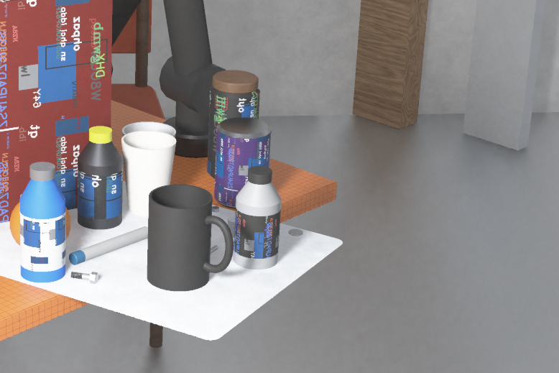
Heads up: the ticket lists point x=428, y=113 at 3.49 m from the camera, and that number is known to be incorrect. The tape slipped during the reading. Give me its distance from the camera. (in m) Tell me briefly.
About 4.83 m.
